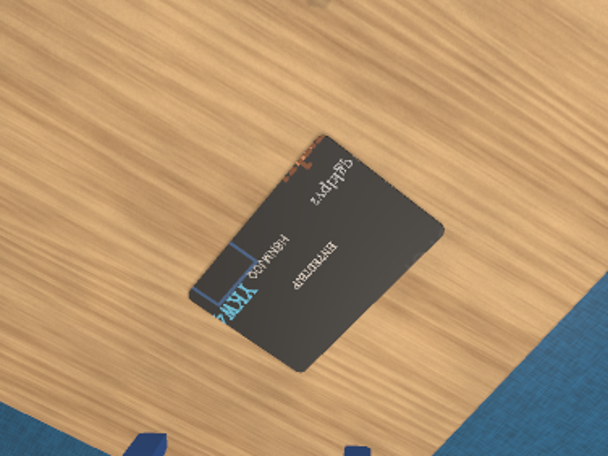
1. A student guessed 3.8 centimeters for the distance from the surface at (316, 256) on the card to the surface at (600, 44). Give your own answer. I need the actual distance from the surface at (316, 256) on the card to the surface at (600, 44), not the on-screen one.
11.6 centimeters.
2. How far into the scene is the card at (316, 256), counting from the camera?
23.1 centimeters.
